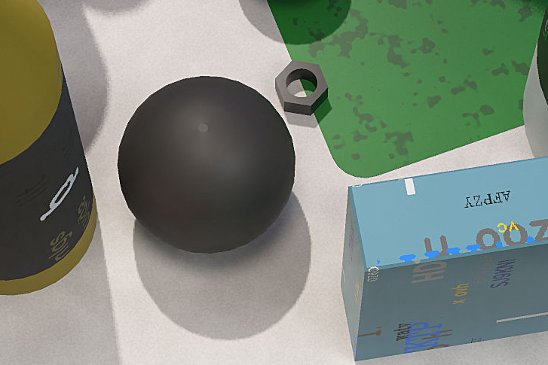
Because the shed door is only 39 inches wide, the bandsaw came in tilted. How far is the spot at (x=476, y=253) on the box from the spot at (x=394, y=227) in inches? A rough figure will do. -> 1
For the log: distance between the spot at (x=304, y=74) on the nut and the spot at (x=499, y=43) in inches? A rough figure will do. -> 3
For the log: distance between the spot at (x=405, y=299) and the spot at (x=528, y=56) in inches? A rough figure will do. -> 5
